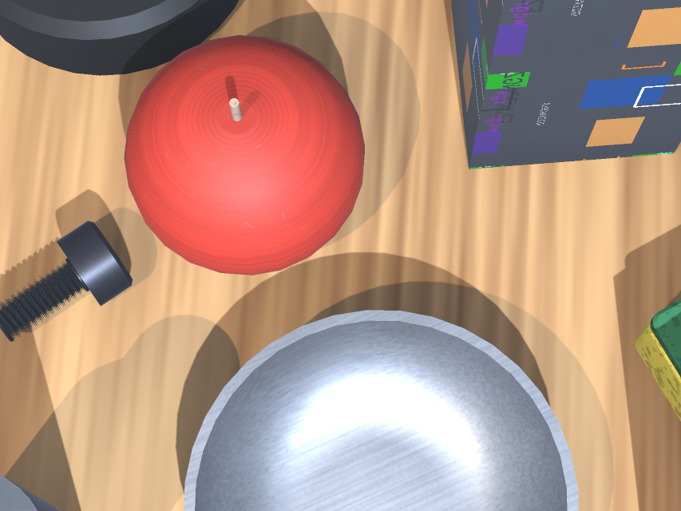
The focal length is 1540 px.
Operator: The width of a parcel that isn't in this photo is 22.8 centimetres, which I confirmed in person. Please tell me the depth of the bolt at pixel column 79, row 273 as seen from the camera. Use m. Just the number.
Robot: 0.439
